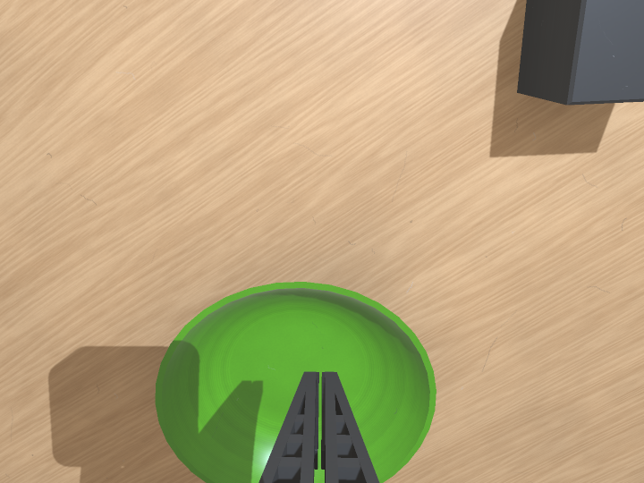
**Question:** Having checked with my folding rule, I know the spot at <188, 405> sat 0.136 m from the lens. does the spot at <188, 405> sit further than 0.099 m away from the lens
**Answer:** yes

